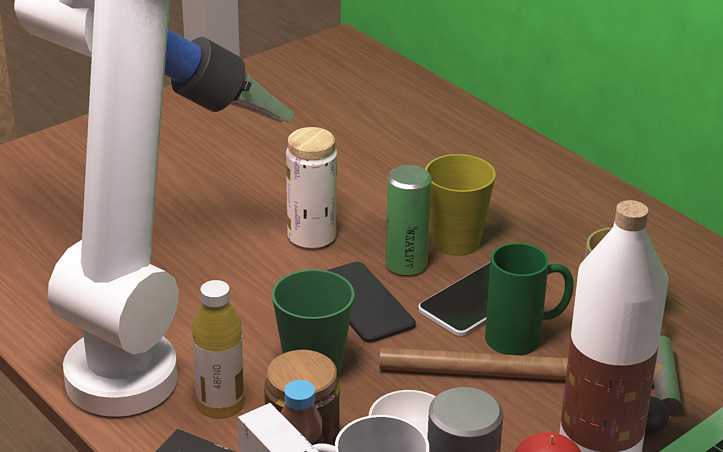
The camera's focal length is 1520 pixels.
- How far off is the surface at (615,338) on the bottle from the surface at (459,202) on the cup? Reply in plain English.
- About 0.42 metres, straight-line.
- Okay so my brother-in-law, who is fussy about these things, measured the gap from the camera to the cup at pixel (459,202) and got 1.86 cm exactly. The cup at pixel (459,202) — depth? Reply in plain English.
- It looks closer to 1.86 metres, so I'd double-check that 1.86 cm.
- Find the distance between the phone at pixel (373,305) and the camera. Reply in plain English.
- Roughly 1.81 metres from the viewpoint.
